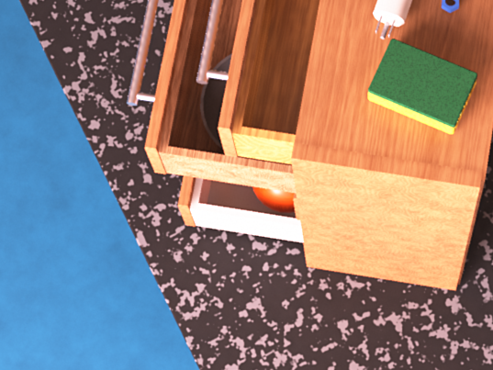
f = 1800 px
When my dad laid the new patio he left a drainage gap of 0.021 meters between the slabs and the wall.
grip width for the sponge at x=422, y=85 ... 0.06 meters.
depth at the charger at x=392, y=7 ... 1.67 meters.
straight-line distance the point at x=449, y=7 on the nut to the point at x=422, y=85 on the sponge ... 0.09 meters.
